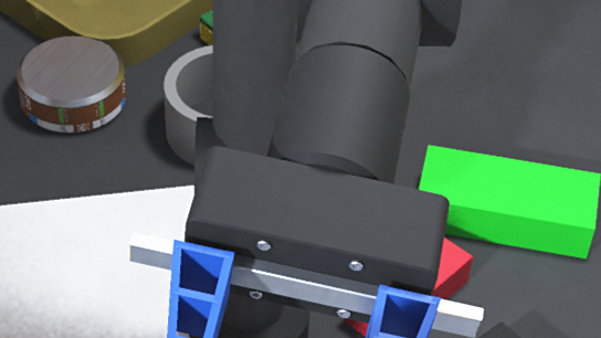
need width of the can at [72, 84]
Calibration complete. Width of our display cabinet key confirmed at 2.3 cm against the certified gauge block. 8.4 cm
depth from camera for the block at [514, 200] 104.8 cm
